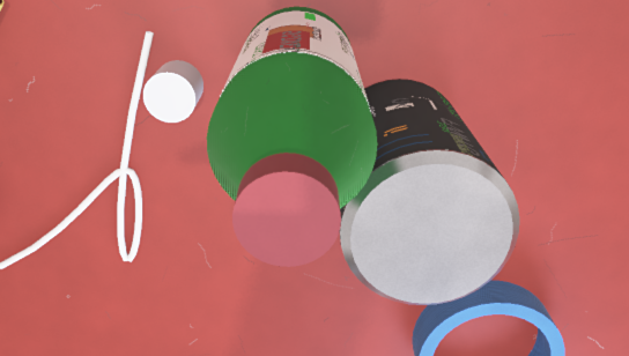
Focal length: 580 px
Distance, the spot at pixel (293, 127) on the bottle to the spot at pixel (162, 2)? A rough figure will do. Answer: Approximately 17 cm.
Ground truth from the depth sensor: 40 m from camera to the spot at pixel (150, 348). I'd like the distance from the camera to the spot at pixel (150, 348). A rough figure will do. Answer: I think there's been a mix-up: it looks like 40 cm, not 40 m.
